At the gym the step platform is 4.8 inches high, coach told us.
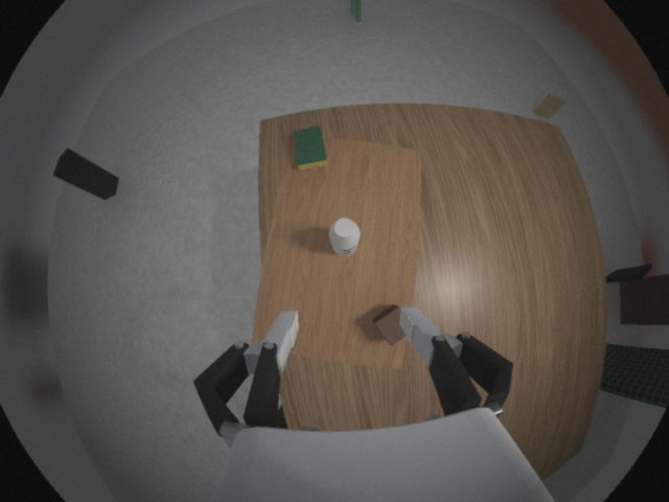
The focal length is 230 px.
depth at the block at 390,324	14.8 inches
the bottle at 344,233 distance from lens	13.2 inches
